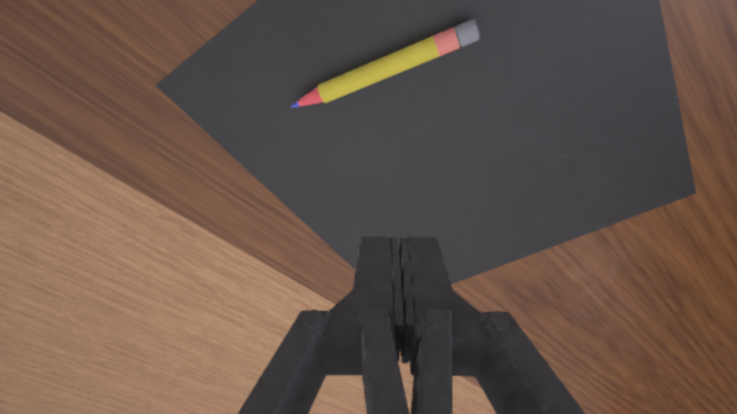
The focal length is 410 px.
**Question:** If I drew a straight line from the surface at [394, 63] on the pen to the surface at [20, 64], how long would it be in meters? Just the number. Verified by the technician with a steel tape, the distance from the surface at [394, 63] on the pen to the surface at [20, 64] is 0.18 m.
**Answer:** 0.18

